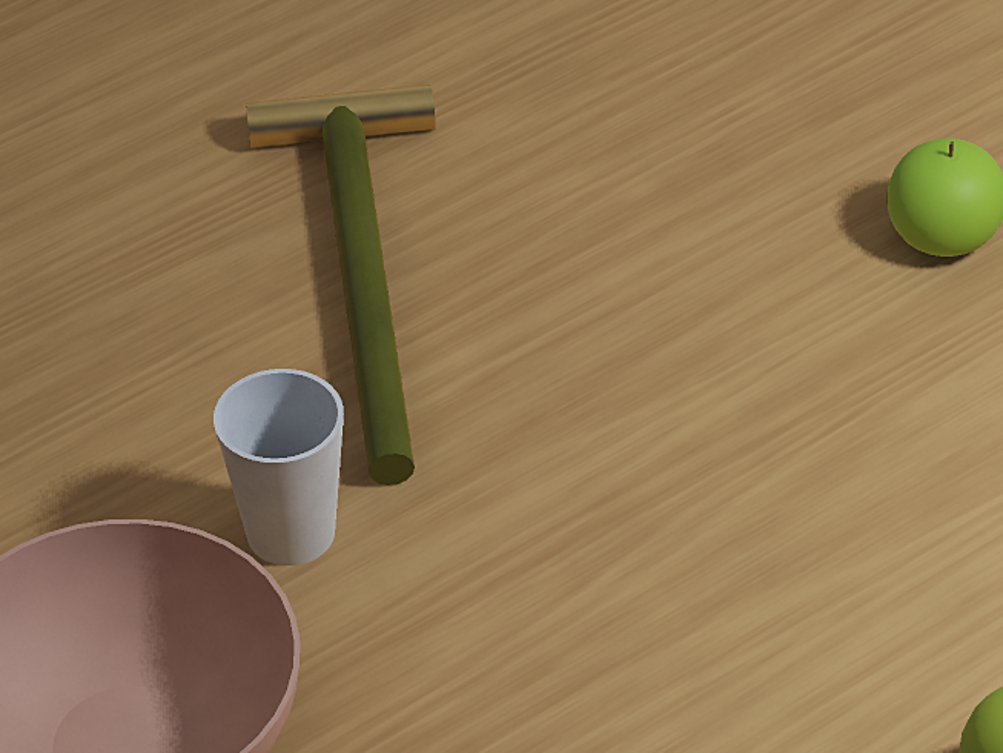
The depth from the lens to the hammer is 2.1 meters.
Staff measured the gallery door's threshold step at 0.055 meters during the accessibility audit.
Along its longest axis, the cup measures 0.1 meters.
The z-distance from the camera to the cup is 1.9 meters.
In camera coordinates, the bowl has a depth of 1.9 meters.
